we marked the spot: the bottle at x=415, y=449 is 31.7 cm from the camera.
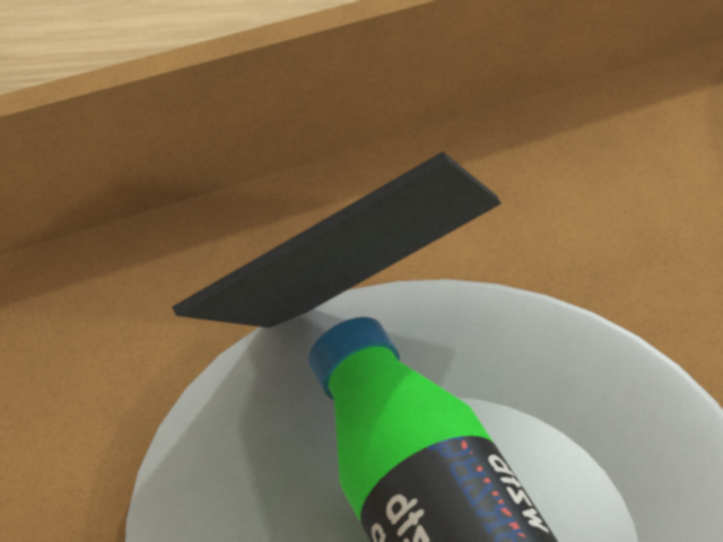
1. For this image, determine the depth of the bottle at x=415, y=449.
31.7 cm from the camera.
